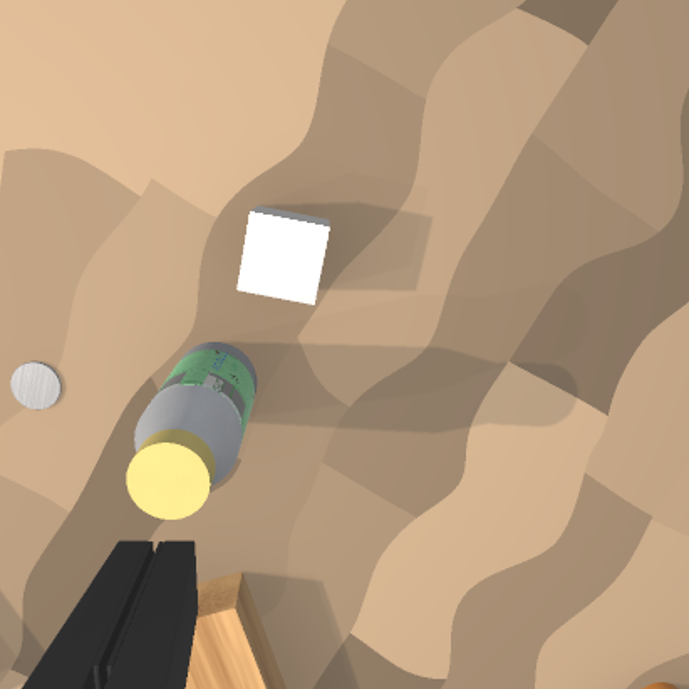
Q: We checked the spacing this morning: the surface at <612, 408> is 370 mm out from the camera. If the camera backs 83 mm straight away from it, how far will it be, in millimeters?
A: 453 mm.
